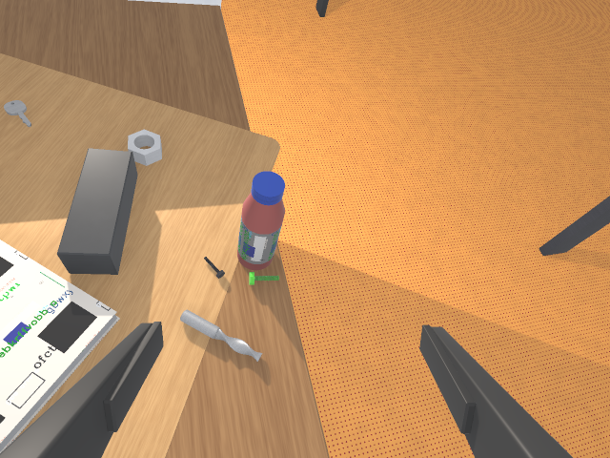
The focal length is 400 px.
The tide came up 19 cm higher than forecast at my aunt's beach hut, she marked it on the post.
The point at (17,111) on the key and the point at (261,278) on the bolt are 39 cm apart.
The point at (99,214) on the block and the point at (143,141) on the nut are 15 cm apart.
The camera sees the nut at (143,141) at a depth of 52 cm.
